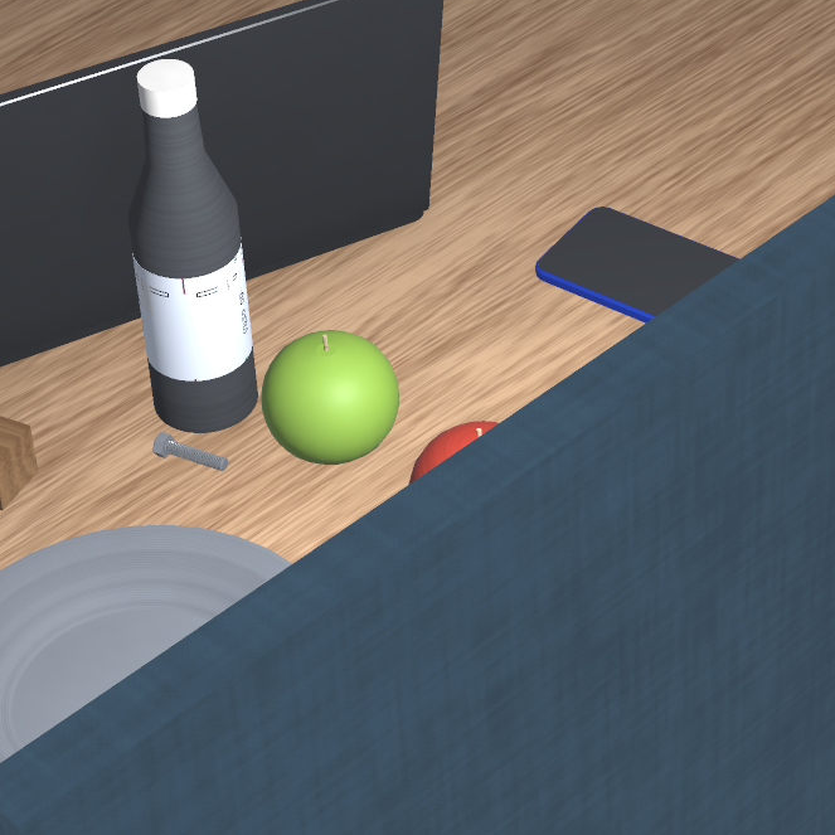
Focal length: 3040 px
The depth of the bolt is 5.6 feet.
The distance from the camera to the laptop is 5.8 feet.
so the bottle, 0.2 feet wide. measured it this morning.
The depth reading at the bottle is 5.7 feet.
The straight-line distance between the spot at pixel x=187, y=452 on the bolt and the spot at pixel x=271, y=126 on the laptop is 0.7 feet.
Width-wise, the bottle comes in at 0.2 feet.
